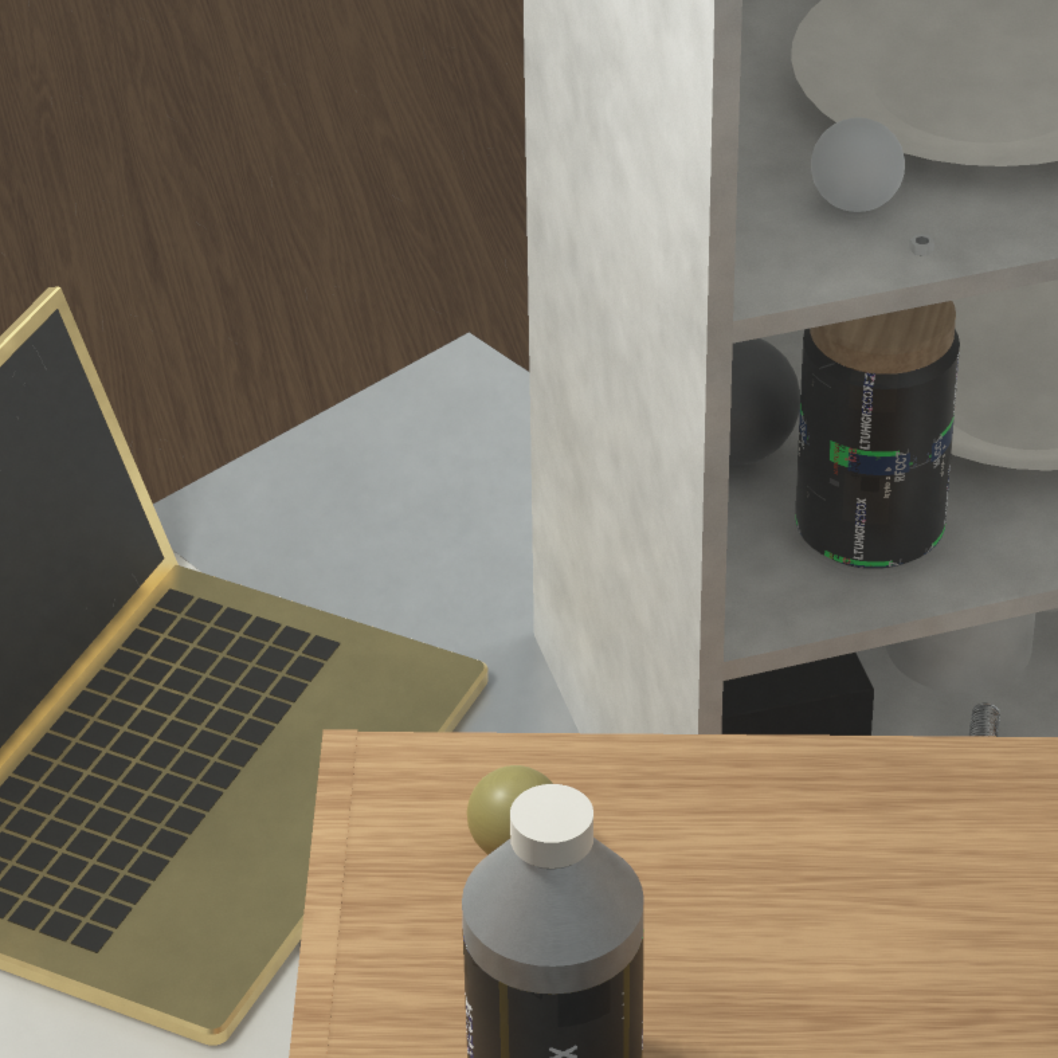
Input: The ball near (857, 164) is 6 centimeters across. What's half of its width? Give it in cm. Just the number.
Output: 3
